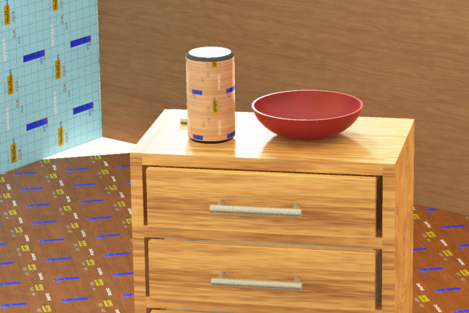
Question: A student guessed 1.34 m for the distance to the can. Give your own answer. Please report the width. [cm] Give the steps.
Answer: Depth ≈ 306.7 cm
Opposite edges: (186, 95), (234, 94)
Apparent span = √((234 - 186)² + (95 - 94)²) = 48 px
Focal length ≈ 2250 px
True span = depth · apparent span / focal length = 306.7 · 48 / 2250 = 6.5 cm
